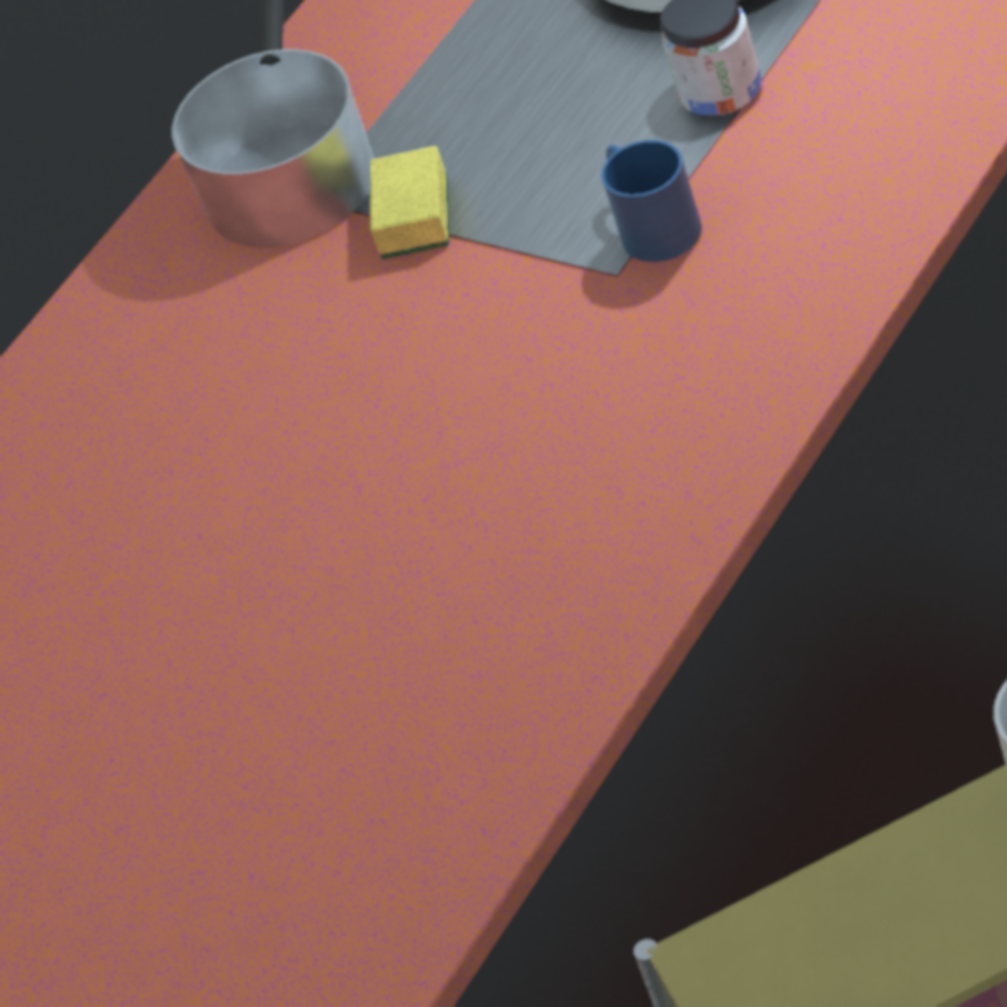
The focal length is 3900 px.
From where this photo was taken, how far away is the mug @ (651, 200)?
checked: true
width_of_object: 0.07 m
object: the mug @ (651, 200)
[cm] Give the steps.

True size = 7.0 cm, as given
Edge pixels: (611, 211), (689, 187)
Apparent size = √((689 - 611)² + (211 - 187)²) = 82 px
Distance = focal length × true size / apparent size = 3900 × 7.0 / 82 = 332.9 cm
